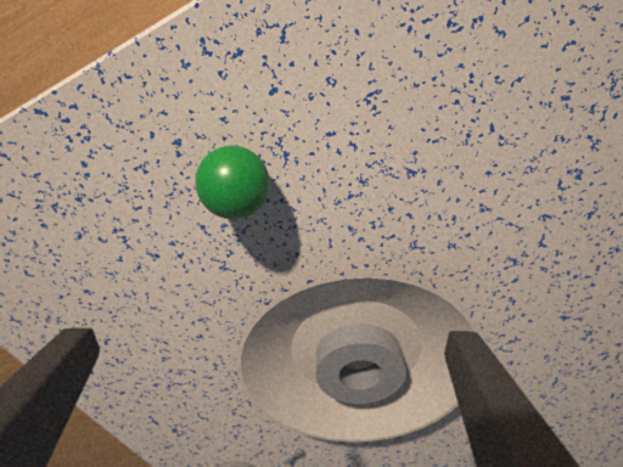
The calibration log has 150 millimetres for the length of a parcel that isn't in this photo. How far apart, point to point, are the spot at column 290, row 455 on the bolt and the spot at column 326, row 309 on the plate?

182 millimetres

